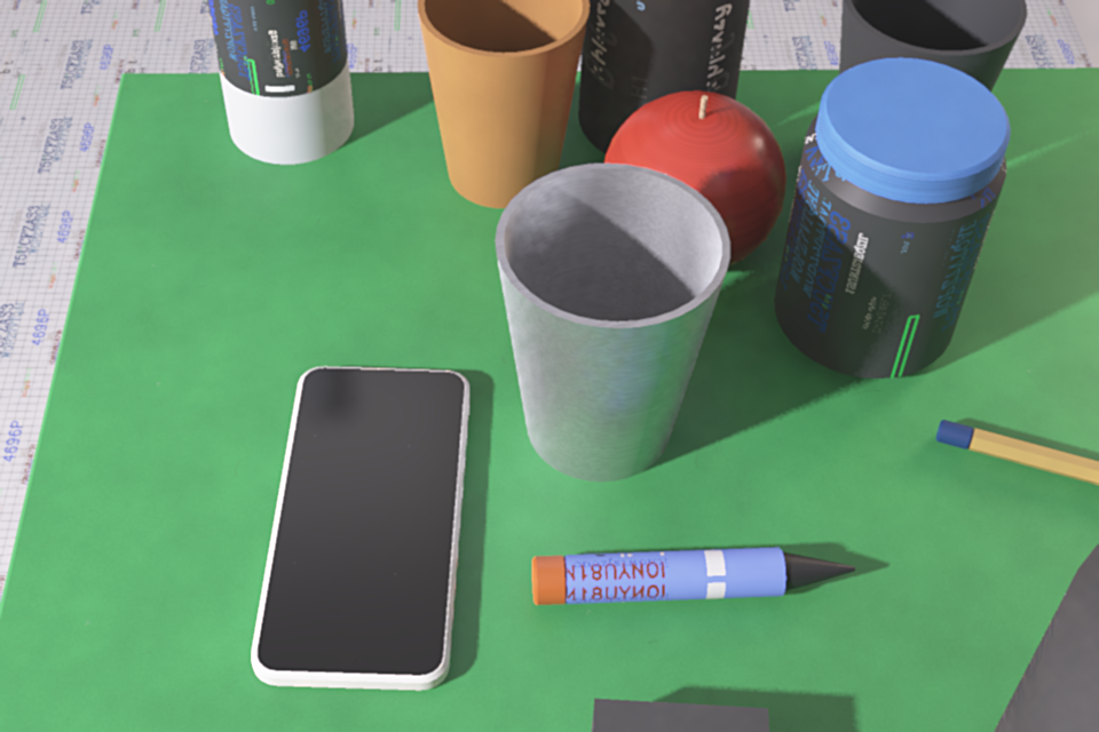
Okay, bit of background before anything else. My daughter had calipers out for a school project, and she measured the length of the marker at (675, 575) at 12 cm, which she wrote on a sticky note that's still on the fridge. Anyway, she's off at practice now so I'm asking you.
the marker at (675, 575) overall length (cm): 12
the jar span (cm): 13
